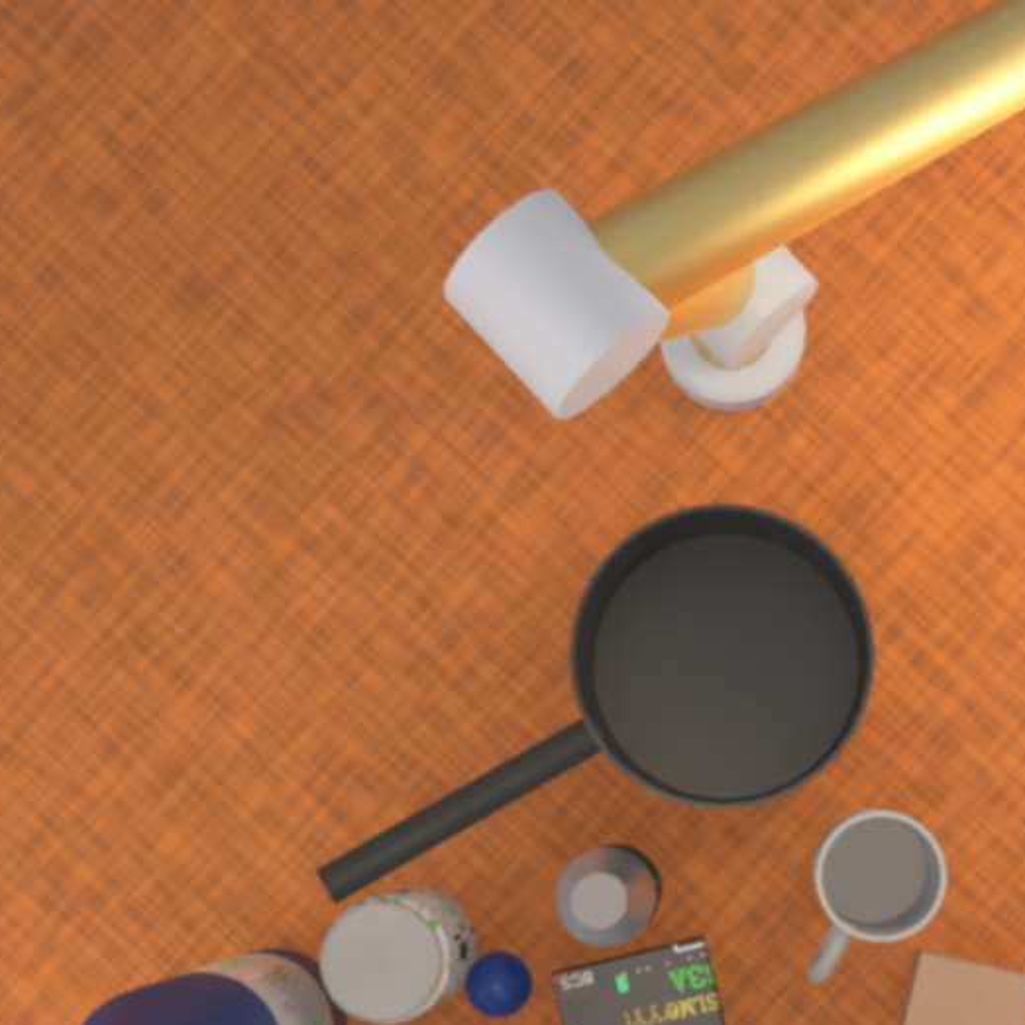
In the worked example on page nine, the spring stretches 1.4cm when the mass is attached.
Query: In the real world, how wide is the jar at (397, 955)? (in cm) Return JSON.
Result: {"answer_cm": 6.8}
